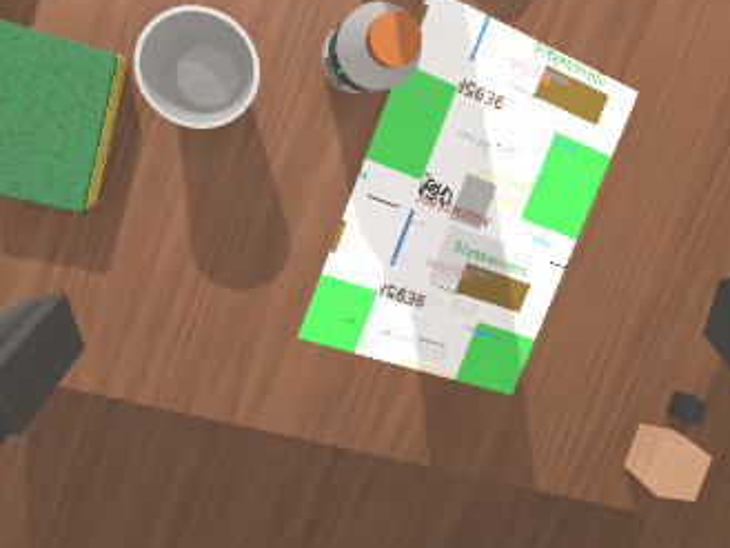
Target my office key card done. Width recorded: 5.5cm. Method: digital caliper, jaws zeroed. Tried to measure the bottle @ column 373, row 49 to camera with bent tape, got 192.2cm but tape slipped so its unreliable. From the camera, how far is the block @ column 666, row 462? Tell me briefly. It's about 52.3cm away.
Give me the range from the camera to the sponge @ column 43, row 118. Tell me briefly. The camera is 34.3cm from the sponge @ column 43, row 118.
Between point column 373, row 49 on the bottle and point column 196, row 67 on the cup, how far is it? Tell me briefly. Somewhere around 15.3cm.
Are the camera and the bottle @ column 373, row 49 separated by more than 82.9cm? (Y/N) N
